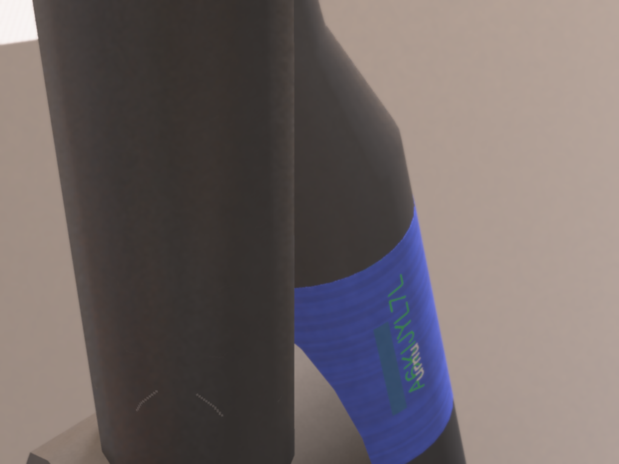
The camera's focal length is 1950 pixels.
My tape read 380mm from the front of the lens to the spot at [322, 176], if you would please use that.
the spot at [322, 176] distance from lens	380mm
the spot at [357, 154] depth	383mm
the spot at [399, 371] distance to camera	412mm
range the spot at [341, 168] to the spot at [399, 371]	54mm
